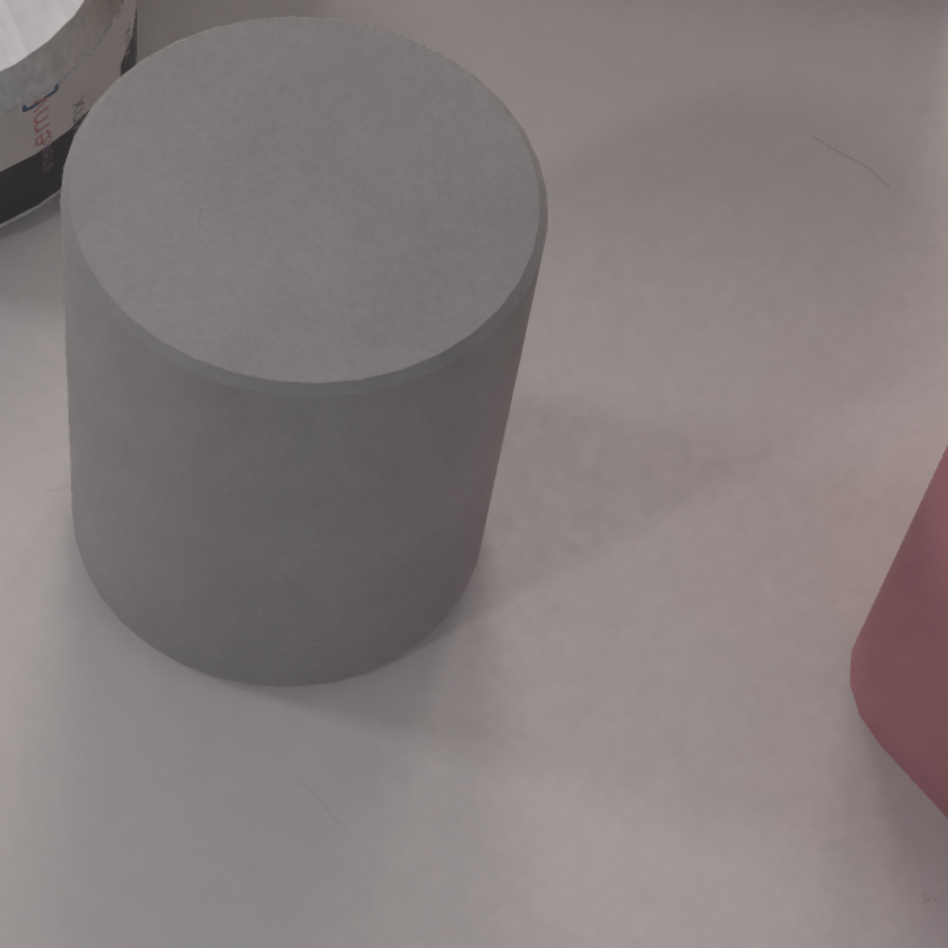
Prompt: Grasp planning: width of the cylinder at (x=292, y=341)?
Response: 5.9 cm

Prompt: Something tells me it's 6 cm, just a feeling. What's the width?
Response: 5.9 cm

